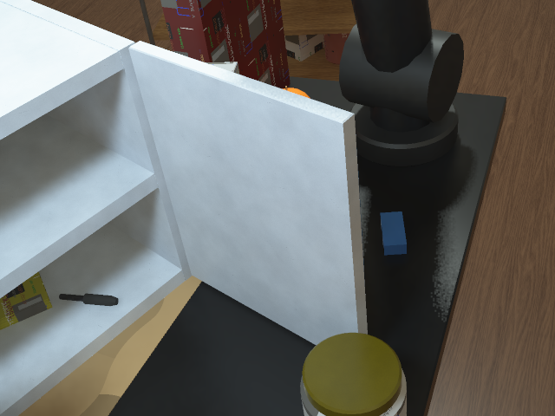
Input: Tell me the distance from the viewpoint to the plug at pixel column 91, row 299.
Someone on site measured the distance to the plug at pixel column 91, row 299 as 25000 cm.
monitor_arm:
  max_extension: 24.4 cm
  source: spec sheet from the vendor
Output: I think there's been a mix-up: it looks like 78.2 cm, not 25000 cm.
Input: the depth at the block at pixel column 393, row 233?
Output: 82.2 cm.
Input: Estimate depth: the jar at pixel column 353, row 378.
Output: 58.5 cm.
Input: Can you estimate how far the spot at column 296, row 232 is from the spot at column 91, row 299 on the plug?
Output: 26.7 cm.
